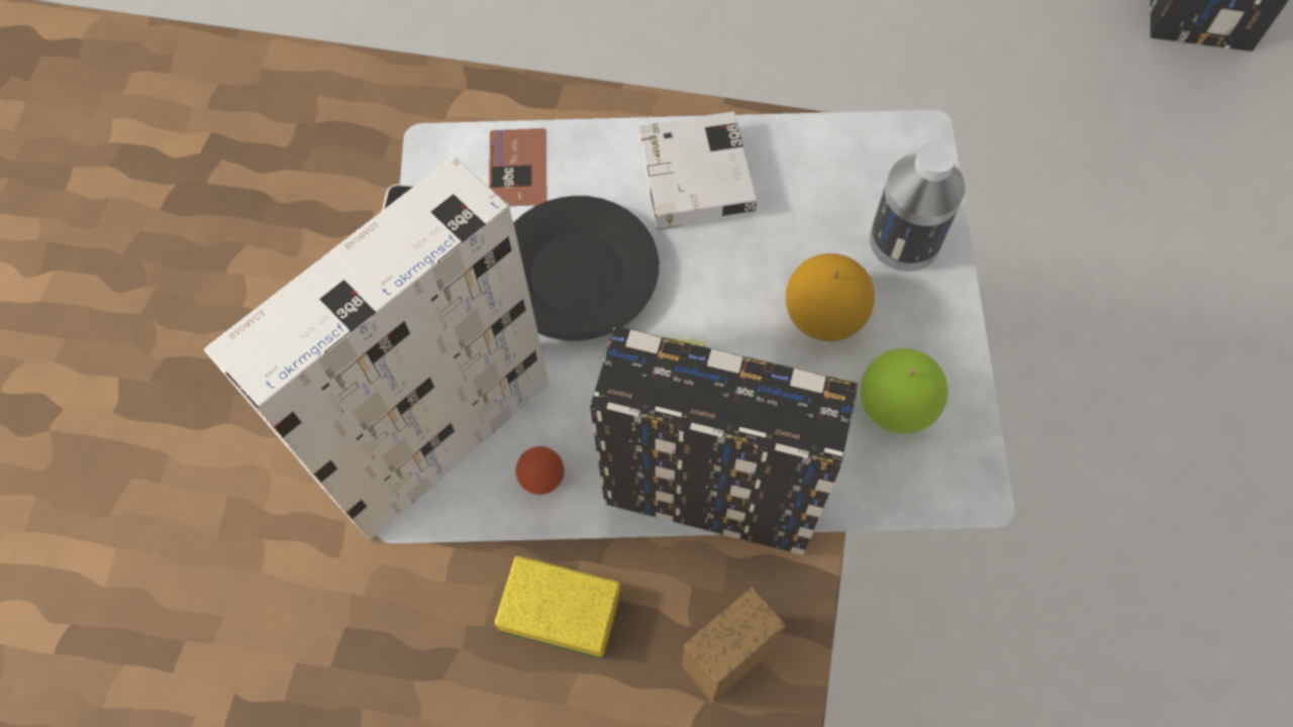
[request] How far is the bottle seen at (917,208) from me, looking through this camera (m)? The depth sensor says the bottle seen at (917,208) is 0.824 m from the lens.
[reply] 0.824 m.
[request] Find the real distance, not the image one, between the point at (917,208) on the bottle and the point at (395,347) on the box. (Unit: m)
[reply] Approx. 0.394 m.
